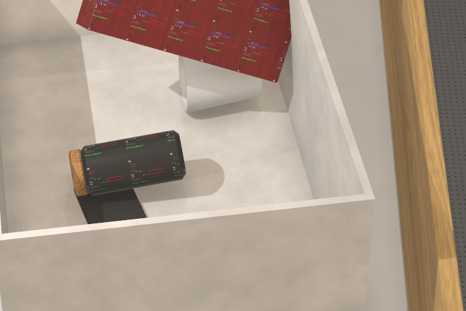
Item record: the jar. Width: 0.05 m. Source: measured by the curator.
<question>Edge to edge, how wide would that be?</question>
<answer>The span of the jar from edge to edge is 0.05 m.</answer>
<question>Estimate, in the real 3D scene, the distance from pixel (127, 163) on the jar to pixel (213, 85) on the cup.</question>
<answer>Measured point to point, pixel (127, 163) on the jar and pixel (213, 85) on the cup are 0.15 m apart.</answer>
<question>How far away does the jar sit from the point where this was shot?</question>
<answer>Seen from the camera, the jar lies at a depth of 1.52 m.</answer>
